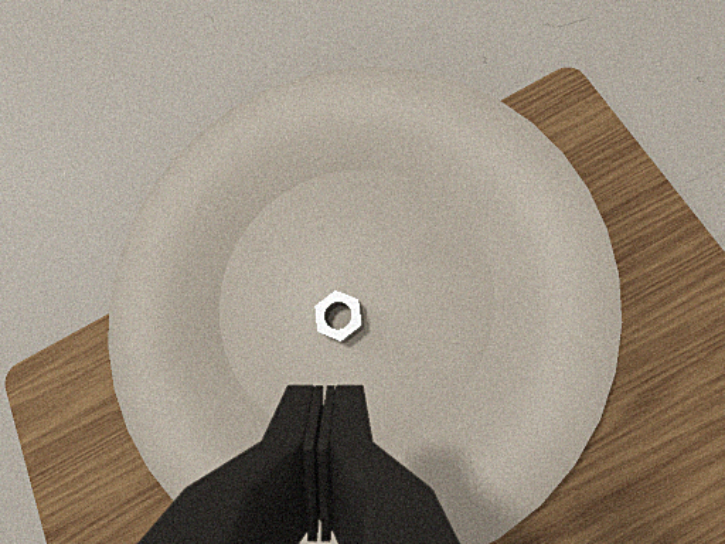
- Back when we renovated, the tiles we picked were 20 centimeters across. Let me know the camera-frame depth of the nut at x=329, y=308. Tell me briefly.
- About 22.6 centimeters.
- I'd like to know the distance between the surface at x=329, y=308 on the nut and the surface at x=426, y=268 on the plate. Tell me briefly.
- Roughly 4.7 centimeters.
